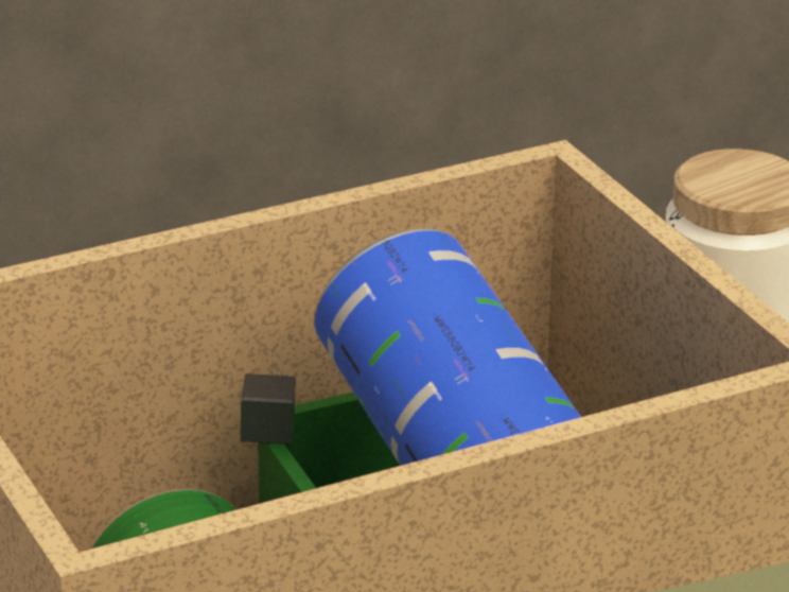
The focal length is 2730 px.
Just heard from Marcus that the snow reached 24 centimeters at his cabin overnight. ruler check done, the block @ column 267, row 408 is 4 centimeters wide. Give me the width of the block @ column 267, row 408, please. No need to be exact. 4 centimeters
